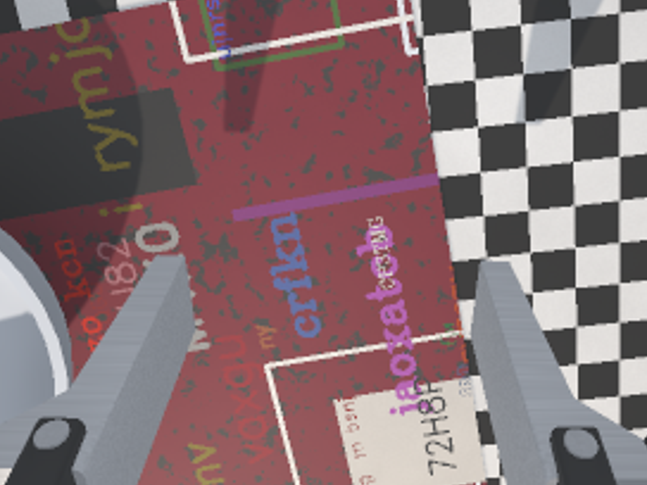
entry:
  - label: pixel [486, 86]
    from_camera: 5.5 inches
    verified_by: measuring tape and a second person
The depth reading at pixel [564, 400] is 3.7 inches.
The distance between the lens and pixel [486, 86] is 5.5 inches.
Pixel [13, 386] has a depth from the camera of 6.8 inches.
